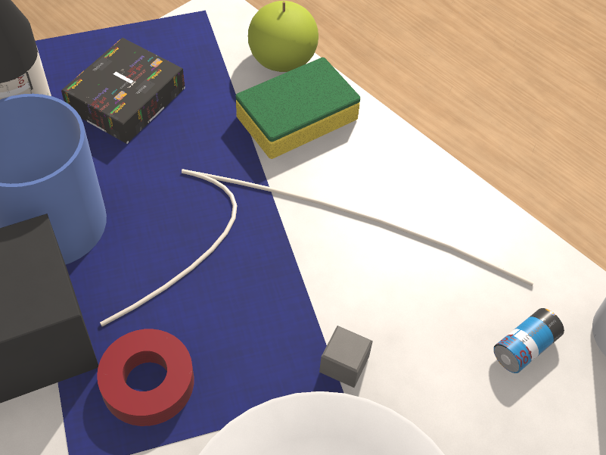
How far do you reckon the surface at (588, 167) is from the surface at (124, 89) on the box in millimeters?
1092
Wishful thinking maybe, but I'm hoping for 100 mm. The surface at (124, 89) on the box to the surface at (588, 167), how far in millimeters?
1092
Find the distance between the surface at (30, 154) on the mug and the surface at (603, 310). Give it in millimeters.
469
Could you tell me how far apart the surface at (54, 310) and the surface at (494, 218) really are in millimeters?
372
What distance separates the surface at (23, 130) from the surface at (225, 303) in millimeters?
212
